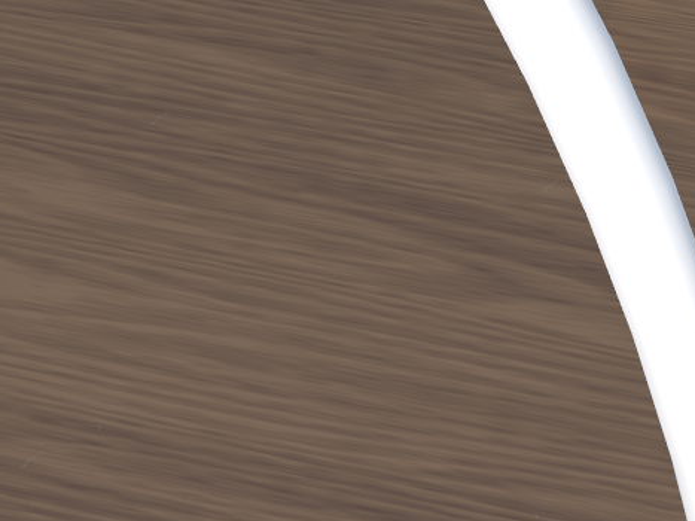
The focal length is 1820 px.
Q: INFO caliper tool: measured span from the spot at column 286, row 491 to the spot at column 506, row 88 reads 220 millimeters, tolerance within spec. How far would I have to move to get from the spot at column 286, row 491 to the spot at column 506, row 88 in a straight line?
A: 220 millimeters
